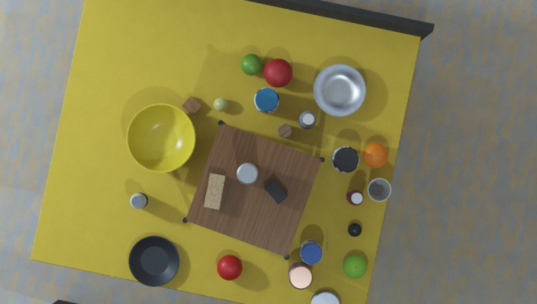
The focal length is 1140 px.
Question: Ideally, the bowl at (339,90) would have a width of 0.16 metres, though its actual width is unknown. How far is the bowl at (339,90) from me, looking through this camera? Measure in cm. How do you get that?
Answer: Physical size ≈ 14.5 cm
Edge pixels: (313, 90), (365, 90)
Size in pixels = 365 - 313 = 52 px
Distance = focal length * physical size / size in pixels = 1140 * 14.5 / 52 = 317.9 cm
